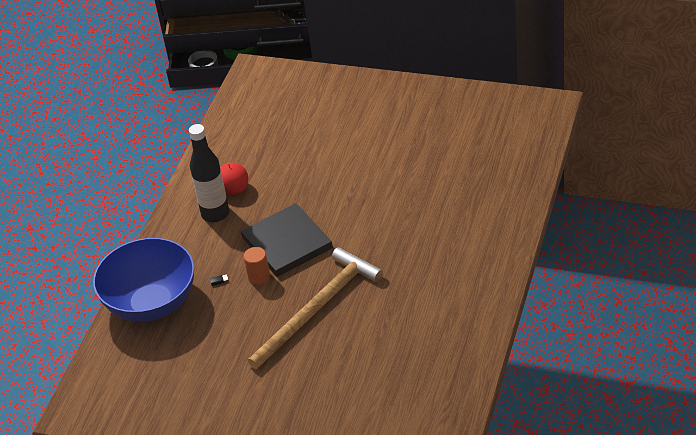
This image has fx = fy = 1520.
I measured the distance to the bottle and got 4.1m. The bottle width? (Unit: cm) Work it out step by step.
Depth ≈ 410.0 cm (from the question)
Edges: (192, 176), (220, 170)
Span in the image = √((220 - 192)² + (176 - 170)²) = 29 px
True span = depth × span in the image / focal length = 410.0 × 29 / 1520 = 7.8 cm
